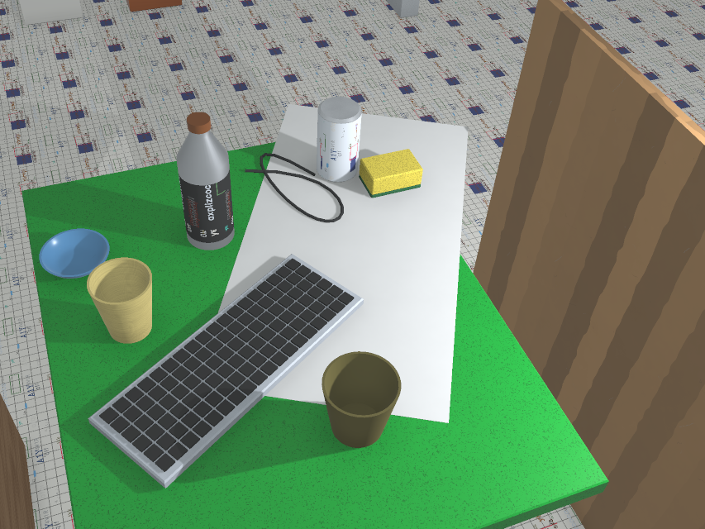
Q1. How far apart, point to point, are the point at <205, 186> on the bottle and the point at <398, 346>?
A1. 332 millimetres

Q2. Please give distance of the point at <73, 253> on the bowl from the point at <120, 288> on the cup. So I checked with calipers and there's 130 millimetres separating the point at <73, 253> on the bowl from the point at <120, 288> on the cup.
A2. 130 millimetres

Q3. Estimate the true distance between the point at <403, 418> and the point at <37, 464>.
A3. 933 millimetres

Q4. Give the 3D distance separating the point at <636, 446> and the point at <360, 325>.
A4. 567 millimetres

